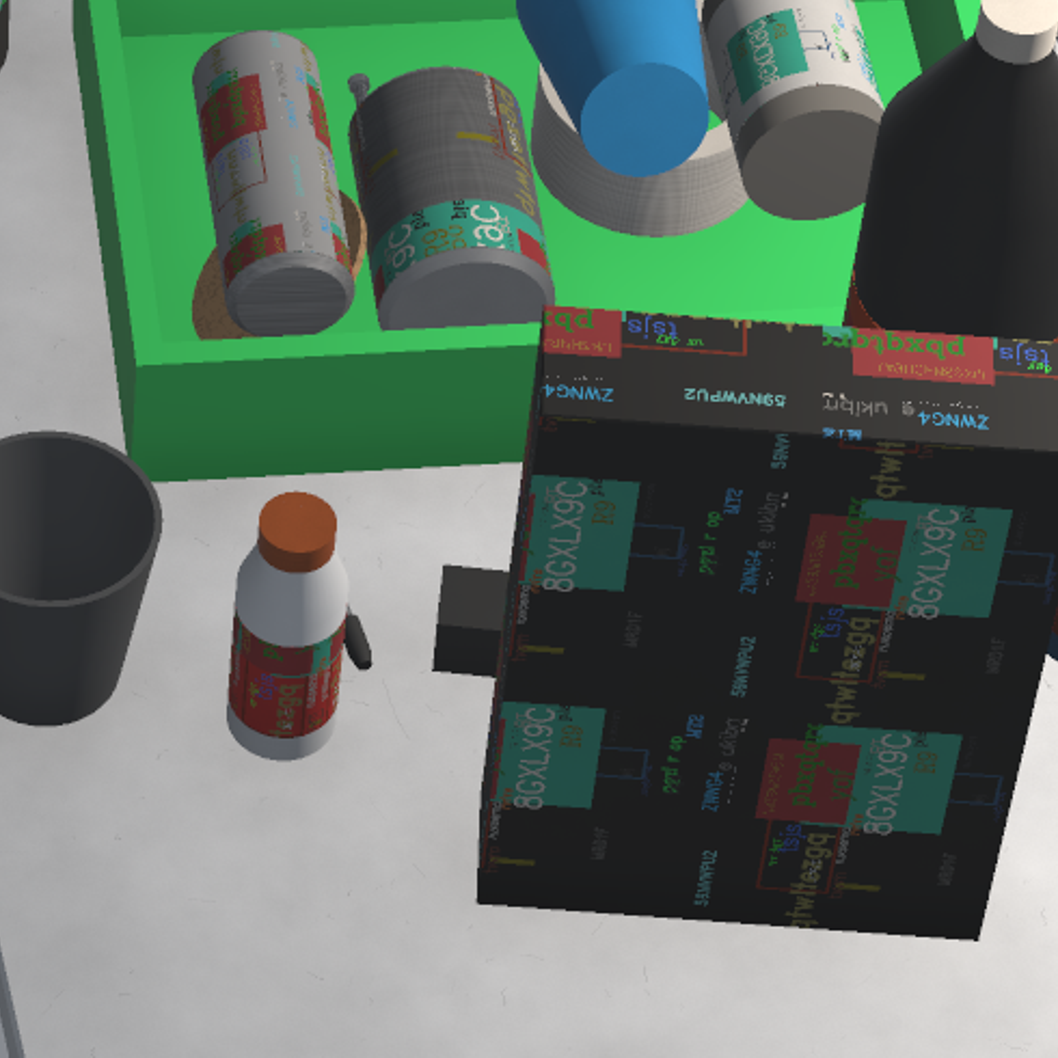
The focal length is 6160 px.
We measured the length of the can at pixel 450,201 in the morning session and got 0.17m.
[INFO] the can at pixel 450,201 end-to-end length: 0.17m
